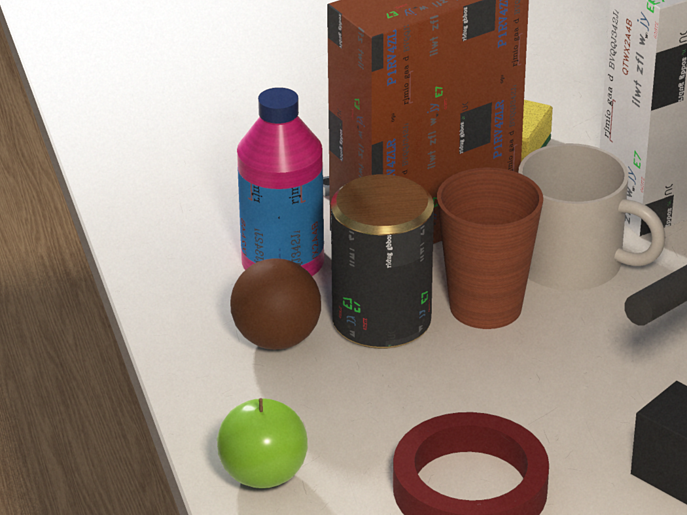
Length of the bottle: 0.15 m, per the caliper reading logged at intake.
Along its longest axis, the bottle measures 0.15 m.
